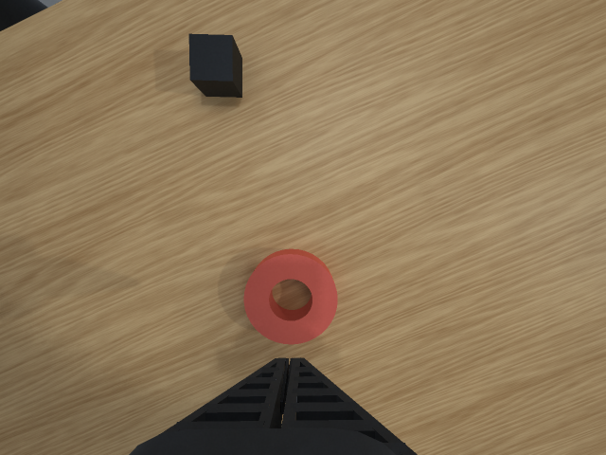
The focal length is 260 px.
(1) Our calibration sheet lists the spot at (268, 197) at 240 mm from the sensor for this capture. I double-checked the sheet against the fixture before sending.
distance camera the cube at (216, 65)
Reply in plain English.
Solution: The depth is 196 mm.
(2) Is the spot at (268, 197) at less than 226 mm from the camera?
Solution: No.
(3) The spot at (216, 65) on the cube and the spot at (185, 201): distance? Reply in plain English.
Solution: I get 116 mm.
